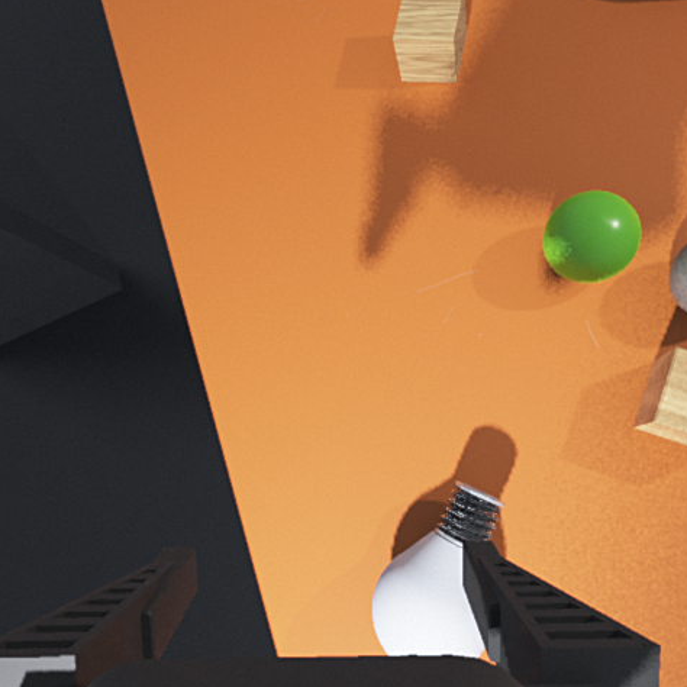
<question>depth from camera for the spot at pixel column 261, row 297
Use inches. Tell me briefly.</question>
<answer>Estimated at 13.1 in.</answer>
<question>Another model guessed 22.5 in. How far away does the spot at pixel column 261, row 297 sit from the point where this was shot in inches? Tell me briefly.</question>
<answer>The camera is 13.1 in from the spot at pixel column 261, row 297.</answer>
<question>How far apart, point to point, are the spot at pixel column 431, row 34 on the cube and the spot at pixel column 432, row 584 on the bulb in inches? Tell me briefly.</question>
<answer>11.4 in</answer>
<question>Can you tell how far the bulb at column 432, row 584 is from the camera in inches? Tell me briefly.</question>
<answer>I'd estimate 8.8 in.</answer>
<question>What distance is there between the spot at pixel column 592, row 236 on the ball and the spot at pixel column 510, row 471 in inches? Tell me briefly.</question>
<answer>About 4.8 in, straight-line.</answer>
